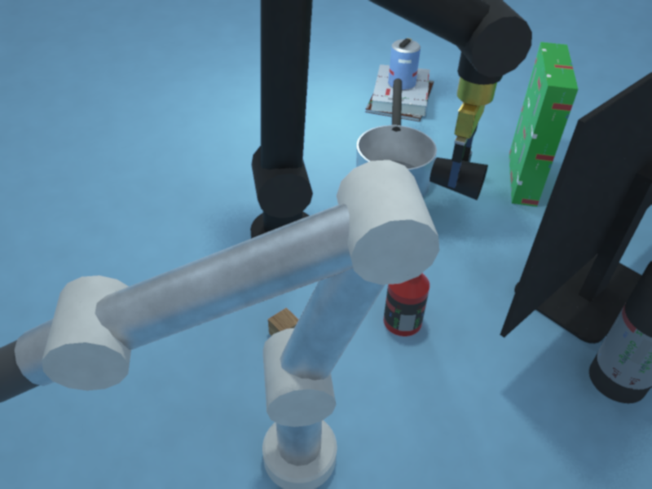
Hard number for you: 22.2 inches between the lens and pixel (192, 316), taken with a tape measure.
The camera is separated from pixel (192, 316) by 22.2 inches.
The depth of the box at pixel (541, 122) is 45.4 inches.
